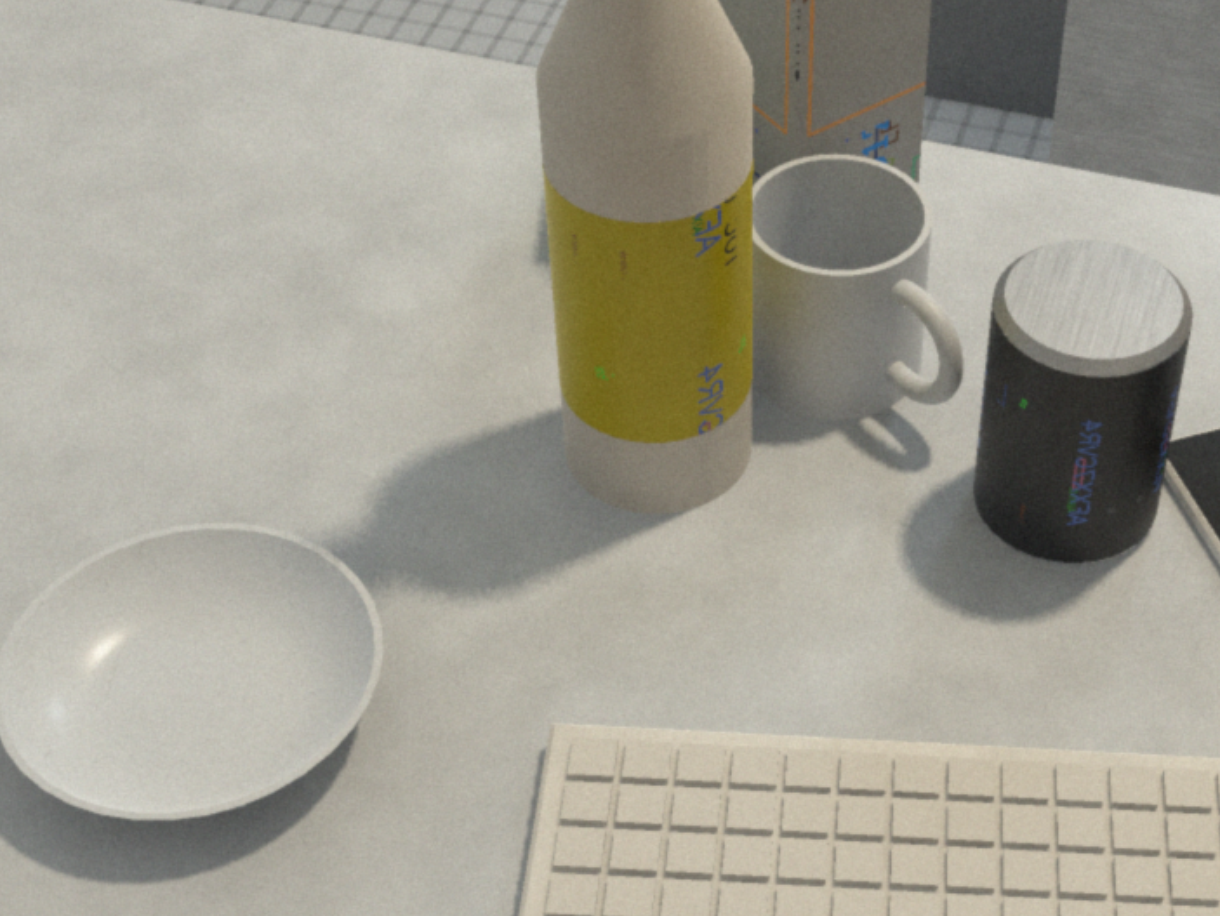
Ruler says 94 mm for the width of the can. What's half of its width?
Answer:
47 mm
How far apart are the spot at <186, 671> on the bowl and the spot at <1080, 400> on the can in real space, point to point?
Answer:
452 mm
